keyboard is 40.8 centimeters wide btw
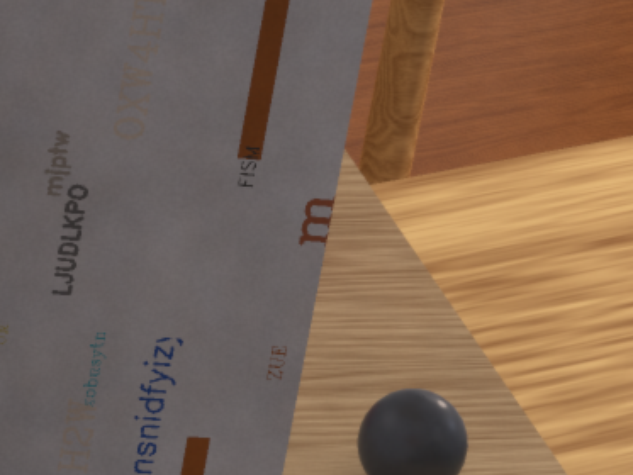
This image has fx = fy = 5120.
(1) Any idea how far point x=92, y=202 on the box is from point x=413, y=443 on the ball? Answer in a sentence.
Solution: The vector from point x=92, y=202 on the box to point x=413, y=443 on the ball has a length of 13.7 centimeters.
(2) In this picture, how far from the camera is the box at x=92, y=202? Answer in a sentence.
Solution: Along the camera's viewing axis, the box at x=92, y=202 is 106.8 centimeters out.
